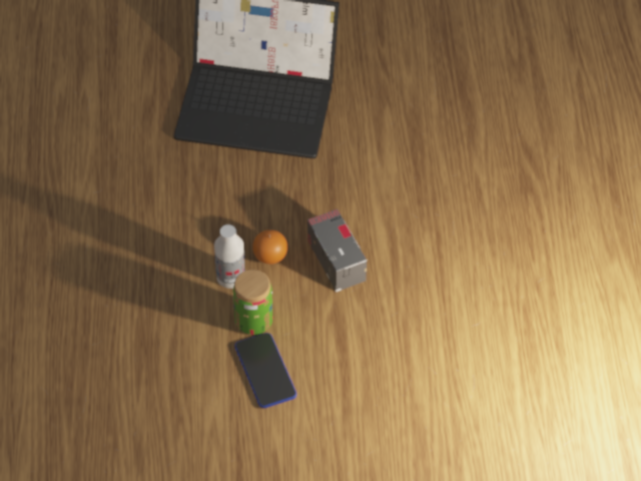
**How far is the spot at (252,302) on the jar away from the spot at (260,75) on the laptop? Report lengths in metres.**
0.65

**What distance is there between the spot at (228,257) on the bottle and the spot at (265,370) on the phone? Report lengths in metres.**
0.23

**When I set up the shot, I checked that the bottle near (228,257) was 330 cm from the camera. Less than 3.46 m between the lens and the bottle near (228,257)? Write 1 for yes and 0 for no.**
1

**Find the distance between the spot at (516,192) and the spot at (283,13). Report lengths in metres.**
0.57

